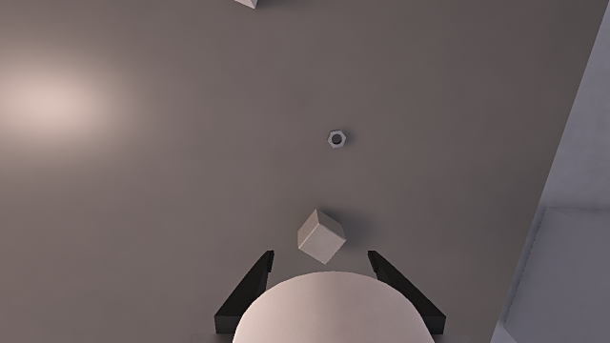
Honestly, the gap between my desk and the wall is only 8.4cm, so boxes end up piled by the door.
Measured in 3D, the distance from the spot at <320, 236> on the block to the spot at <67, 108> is 26.9cm.
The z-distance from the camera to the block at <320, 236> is 25.4cm.
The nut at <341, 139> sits 25.6cm from the camera.
